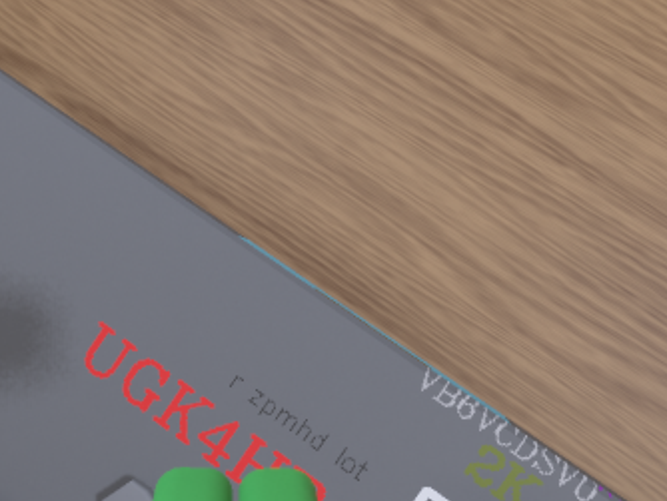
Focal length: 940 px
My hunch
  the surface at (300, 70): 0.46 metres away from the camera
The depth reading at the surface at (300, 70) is 1.051 metres.
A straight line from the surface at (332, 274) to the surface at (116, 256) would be 0.71 metres long.
